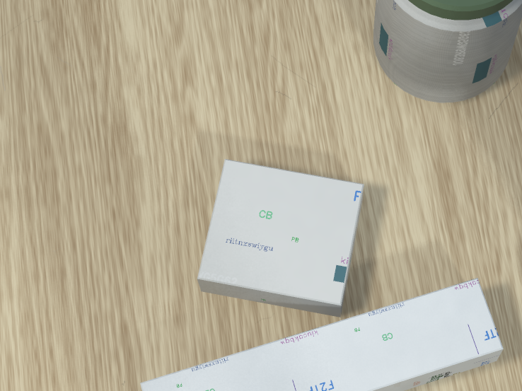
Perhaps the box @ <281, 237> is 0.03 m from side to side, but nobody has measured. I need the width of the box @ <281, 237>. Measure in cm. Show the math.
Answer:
Depth ≈ 79.2 cm
Endpoints: (209, 224), (352, 250)
Apparent size = √((352 - 209)² + (250 - 224)²) = 145 px
Focal length ≈ 1410 px
Real size = depth × apparent size / focal length = 79.2 × 145 / 1410 = 8.1 cm
